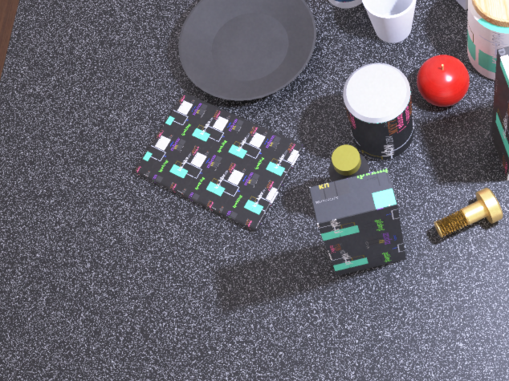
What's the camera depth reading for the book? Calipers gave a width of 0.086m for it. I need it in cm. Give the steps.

True size = 8.6 cm (given)
Endpoints: (197, 203), (239, 117)
Apparent size = sqrt((239 - 197)^2 + (203 - 117)^2) = 96 px
Focal length: about 940 px
Depth = focal length * true size / apparent size = 940 * 8.6 / 96 = 84.2 cm
